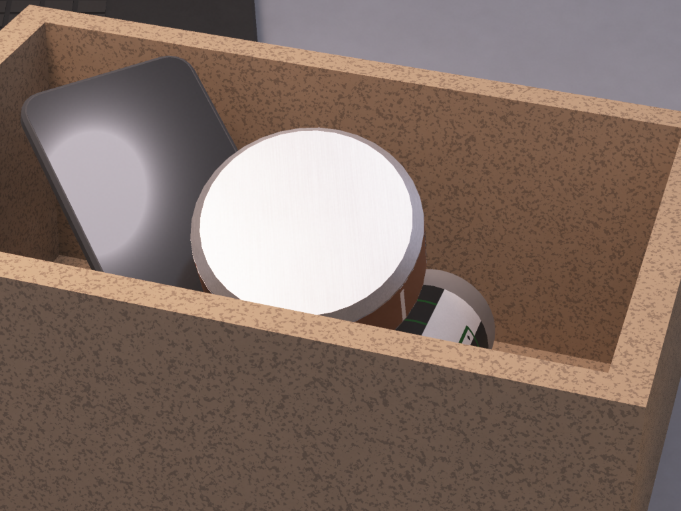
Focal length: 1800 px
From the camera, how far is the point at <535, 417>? 0.561 m
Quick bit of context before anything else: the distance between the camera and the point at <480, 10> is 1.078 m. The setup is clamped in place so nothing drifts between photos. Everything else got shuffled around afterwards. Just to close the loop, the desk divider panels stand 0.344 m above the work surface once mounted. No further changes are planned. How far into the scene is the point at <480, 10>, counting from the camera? 1.078 m
